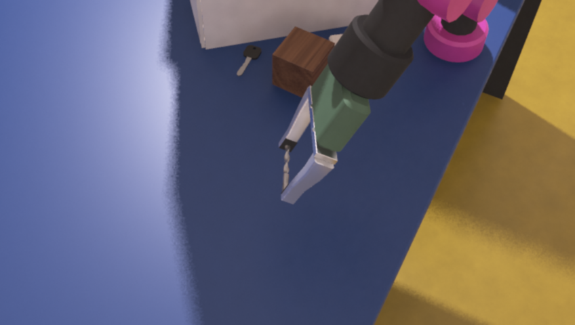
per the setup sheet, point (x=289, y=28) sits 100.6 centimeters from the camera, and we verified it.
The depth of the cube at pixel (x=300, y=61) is 91.2 centimeters.
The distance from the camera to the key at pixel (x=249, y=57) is 98.9 centimeters.
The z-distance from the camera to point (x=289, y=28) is 100.6 centimeters.
